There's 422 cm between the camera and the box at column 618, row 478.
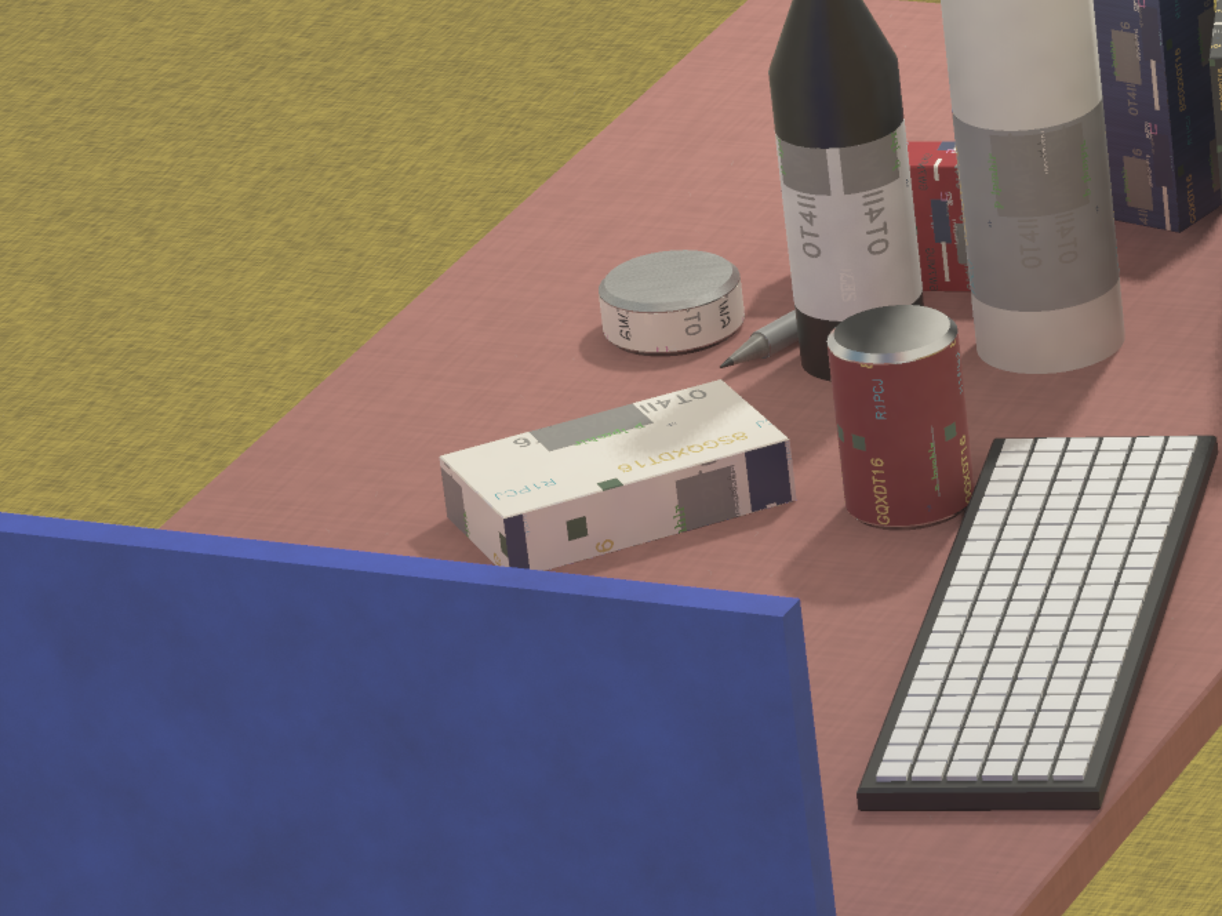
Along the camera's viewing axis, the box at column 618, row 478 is 422 cm out.
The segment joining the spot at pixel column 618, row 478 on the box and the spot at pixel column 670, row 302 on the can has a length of 22 cm.
